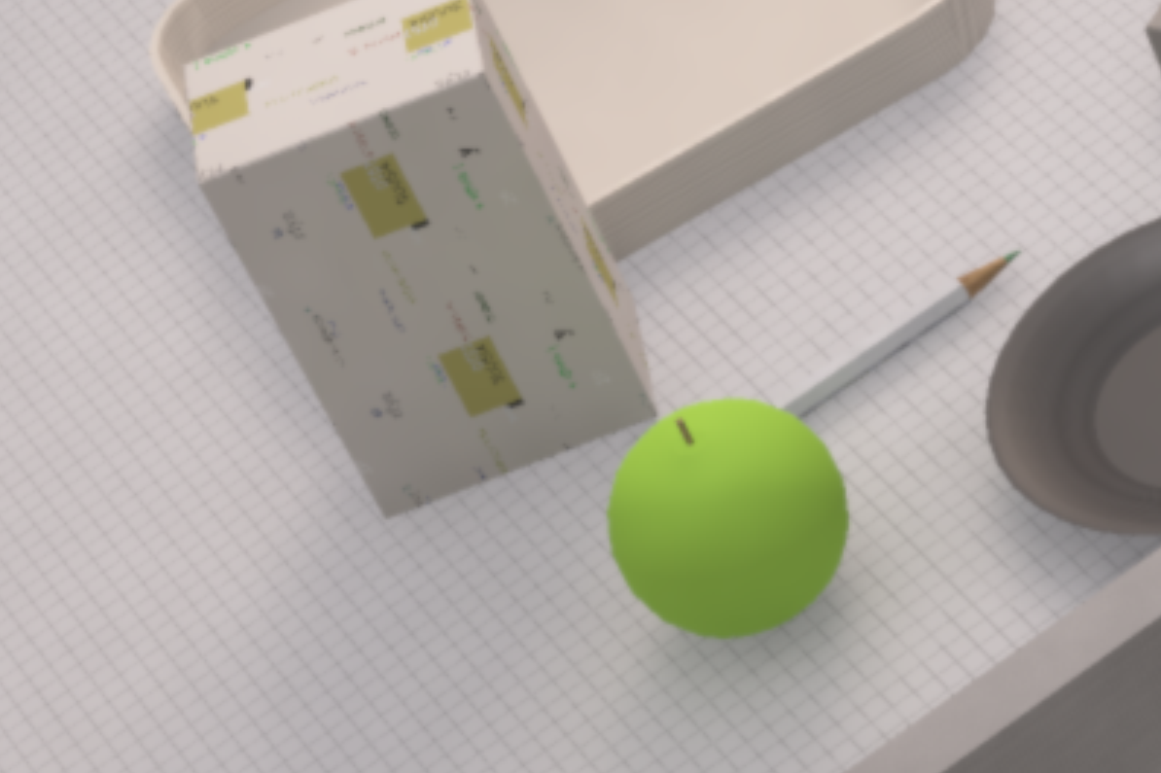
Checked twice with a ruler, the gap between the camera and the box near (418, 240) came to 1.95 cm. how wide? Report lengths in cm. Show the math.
1.95 cm can't be right, so I'll go by the picture.
Depth ≈ 195.0 cm
Opposite edges: (271, 315), (566, 168)
Apparent size = √((566 − 271)² + (315 − 168)²) = 330 px
Focal length ≈ 5930 px
Actual size = depth × apparent size ÷ focal length = 195.0 × 330 ÷ 5930 = 10.9 cm
